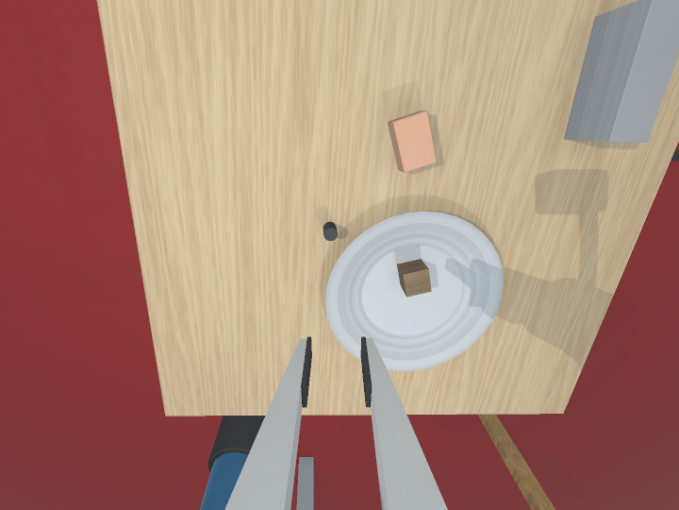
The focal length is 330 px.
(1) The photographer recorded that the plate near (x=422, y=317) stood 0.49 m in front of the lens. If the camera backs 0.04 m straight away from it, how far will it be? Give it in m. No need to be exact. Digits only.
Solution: 0.53
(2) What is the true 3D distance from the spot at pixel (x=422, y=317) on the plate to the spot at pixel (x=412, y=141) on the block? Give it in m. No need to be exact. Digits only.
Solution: 0.26
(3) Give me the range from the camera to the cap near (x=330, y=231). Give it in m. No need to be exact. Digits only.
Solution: 0.41
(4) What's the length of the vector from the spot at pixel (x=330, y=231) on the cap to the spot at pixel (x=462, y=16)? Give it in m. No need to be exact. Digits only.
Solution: 0.28
